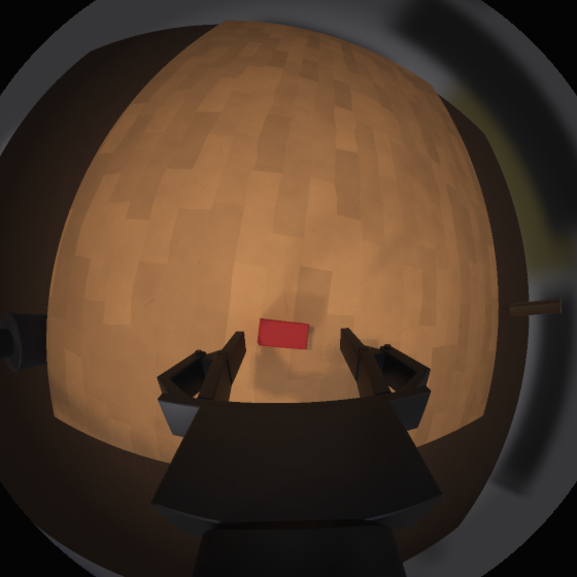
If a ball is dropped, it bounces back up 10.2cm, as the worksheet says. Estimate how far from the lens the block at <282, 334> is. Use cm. Roughly 19.3cm
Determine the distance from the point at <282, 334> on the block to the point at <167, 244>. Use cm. Roughly 15.4cm
